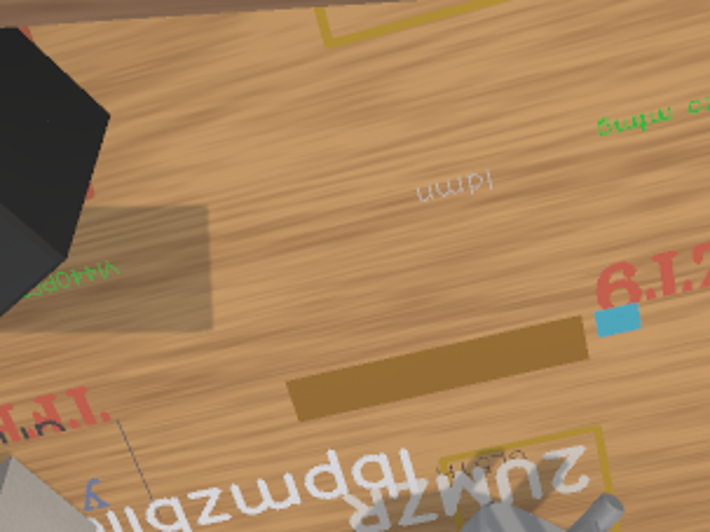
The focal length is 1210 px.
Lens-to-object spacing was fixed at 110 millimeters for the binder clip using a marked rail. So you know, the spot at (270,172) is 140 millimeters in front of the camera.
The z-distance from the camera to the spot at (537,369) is 156 millimeters.
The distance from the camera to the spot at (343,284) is 148 millimeters.
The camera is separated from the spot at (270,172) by 140 millimeters.
